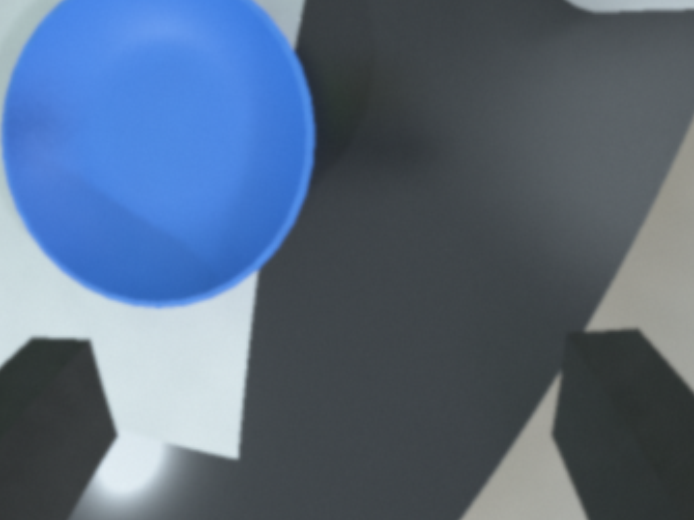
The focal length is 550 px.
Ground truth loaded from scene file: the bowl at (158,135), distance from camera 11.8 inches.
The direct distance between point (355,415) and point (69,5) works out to 12 inches.
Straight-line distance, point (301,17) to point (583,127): 6.8 inches.
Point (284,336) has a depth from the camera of 13.4 inches.
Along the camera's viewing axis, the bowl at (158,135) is 11.8 inches out.
